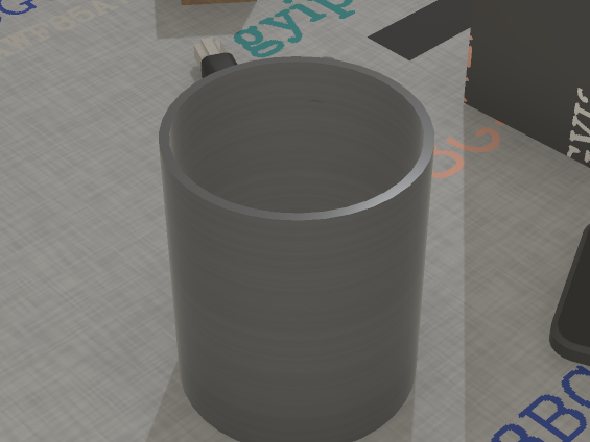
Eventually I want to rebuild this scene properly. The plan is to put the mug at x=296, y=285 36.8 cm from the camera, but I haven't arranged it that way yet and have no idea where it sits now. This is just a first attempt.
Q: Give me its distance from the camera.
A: The depth at the mug at x=296, y=285 is 35.4 cm.
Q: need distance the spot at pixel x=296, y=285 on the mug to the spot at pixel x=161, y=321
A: A straight line from the spot at pixel x=296, y=285 on the mug to the spot at pixel x=161, y=321 would be 10.2 cm long.
